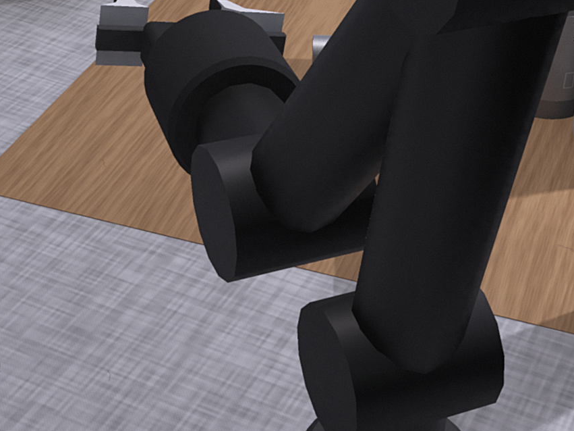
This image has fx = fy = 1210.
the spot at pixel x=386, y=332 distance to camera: 46.6 cm
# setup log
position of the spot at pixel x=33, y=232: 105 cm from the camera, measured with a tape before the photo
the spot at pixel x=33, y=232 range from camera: 105 cm
